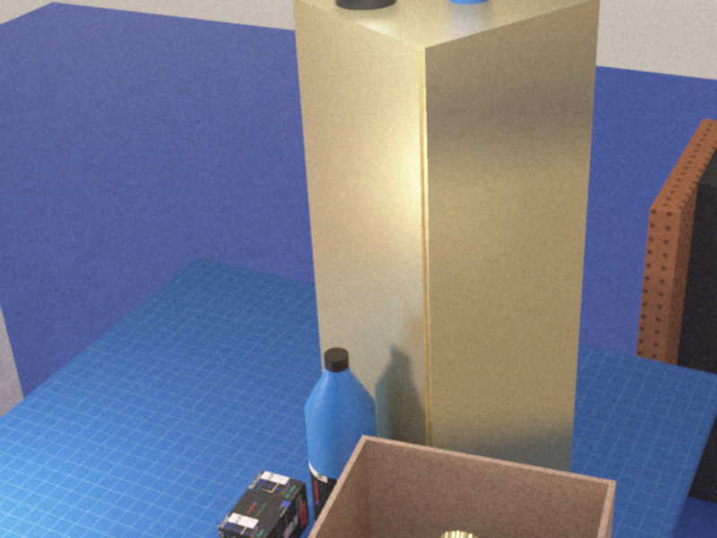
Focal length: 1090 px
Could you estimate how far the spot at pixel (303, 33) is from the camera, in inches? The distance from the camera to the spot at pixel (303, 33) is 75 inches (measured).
75 inches from the camera.
